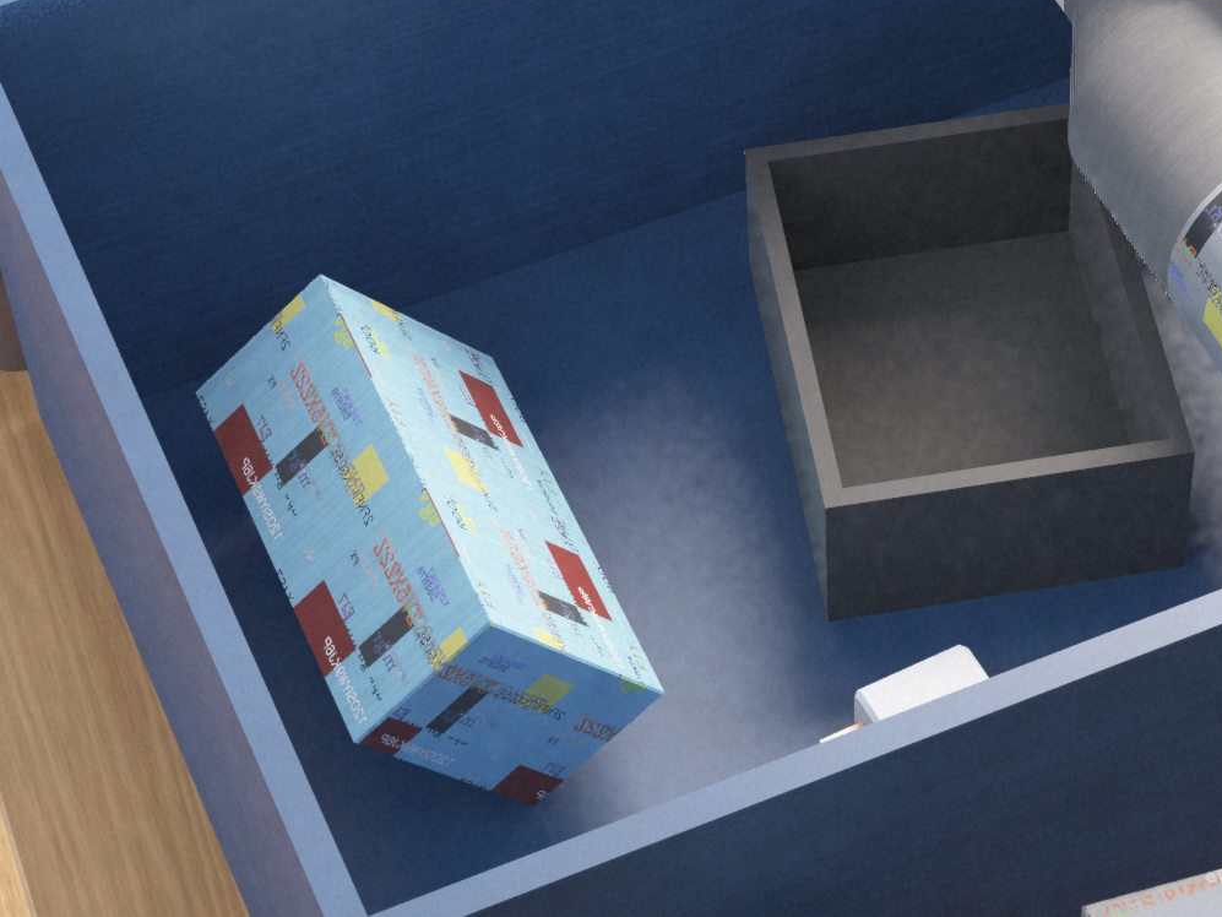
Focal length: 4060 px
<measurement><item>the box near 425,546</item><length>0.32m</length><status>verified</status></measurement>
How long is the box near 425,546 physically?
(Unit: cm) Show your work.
Actual span = 32.0 cm (as stated)
Answer: 32.0 cm
